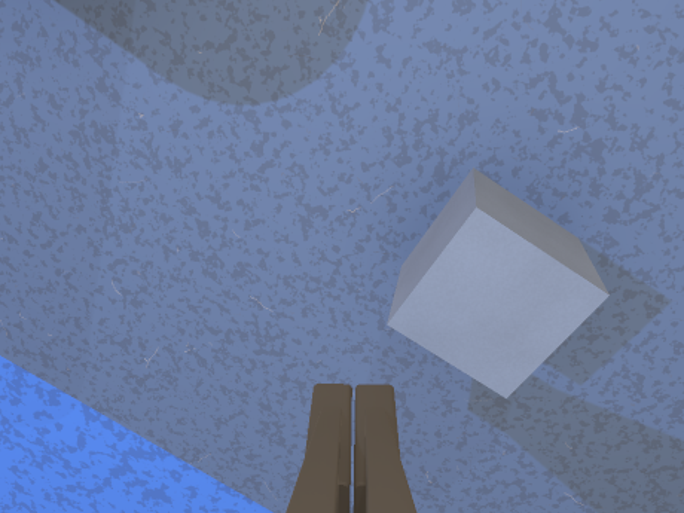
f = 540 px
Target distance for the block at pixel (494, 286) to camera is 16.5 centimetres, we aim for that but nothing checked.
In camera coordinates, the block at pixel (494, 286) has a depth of 14 centimetres.
